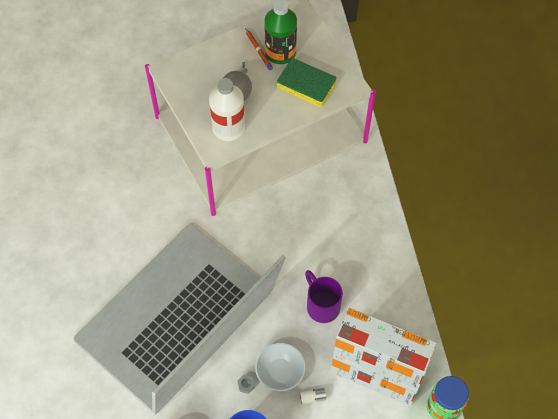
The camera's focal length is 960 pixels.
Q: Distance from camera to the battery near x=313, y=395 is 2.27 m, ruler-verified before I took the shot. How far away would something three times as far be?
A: Going by the figure you gave, it's 6.81 m.
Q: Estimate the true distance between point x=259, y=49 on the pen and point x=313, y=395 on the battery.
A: I get 0.88 m.
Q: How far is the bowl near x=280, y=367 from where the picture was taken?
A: It's 2.33 m away.
